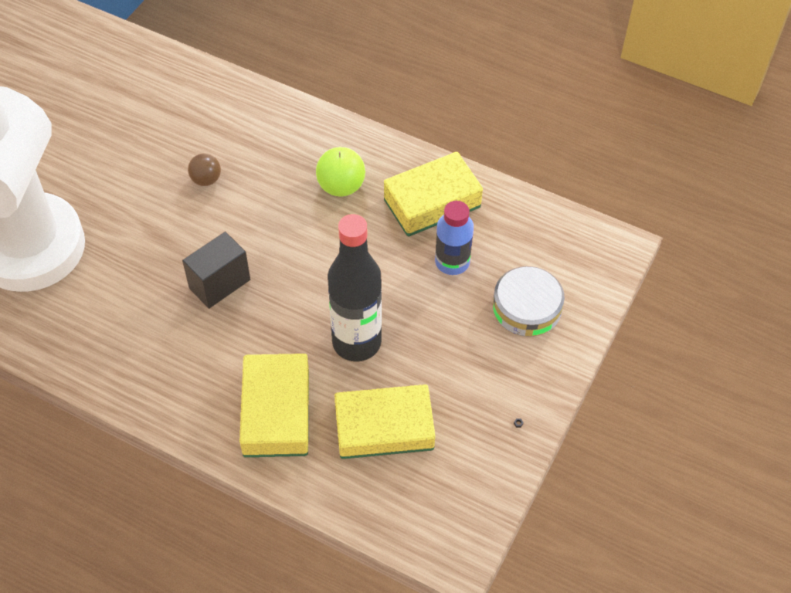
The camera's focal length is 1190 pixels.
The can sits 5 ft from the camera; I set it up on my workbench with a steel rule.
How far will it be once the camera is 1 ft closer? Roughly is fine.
Going by the figure you gave, it's 4 ft.

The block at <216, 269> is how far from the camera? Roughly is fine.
5 ft from the camera.

